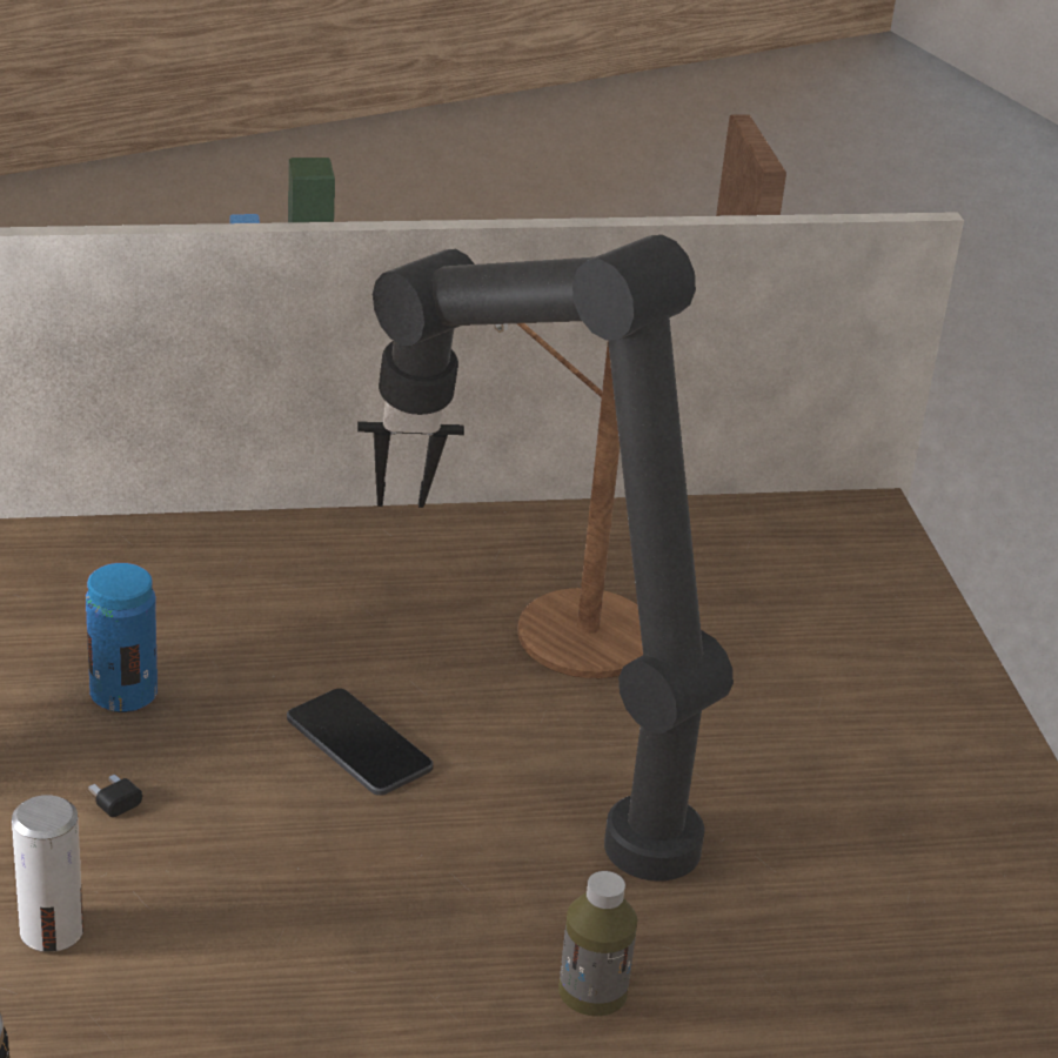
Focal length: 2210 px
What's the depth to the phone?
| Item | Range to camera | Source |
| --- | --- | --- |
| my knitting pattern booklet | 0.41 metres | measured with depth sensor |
About 2.09 metres.
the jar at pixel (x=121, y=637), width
About 0.06 metres.
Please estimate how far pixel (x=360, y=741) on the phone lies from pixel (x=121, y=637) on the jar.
About 0.24 metres.
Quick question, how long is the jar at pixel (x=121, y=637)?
About 0.14 metres.
